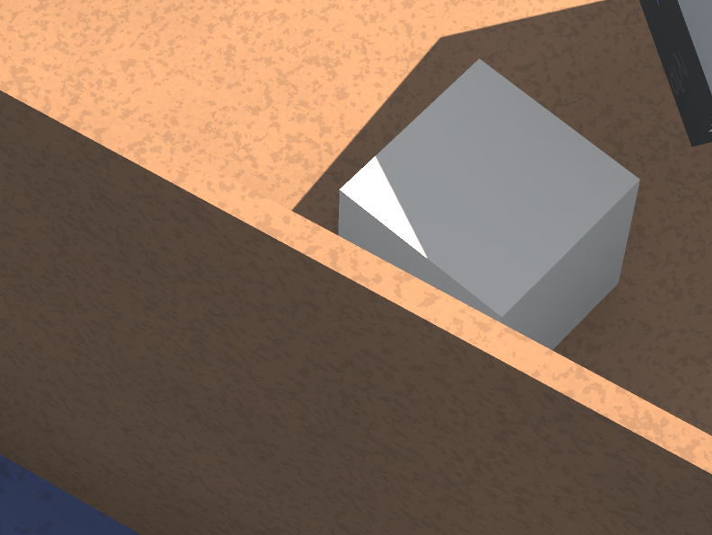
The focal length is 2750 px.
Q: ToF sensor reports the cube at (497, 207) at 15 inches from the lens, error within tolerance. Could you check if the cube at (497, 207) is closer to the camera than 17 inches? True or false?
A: True
